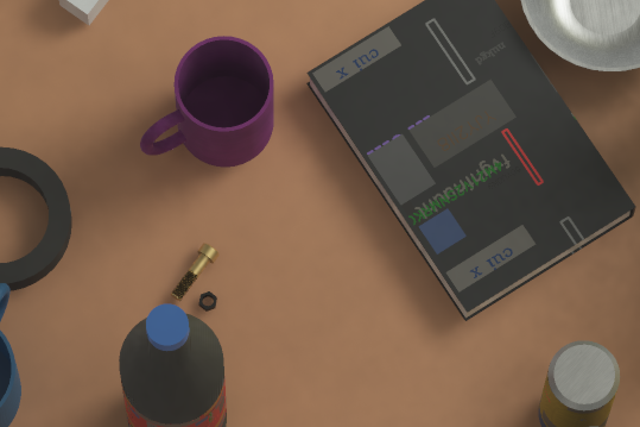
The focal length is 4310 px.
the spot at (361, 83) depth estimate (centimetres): 334
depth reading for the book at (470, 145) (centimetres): 333
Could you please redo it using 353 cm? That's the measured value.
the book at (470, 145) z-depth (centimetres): 353
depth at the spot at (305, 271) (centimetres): 353
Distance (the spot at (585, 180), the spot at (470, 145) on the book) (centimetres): 10
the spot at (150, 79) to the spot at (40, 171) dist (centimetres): 13
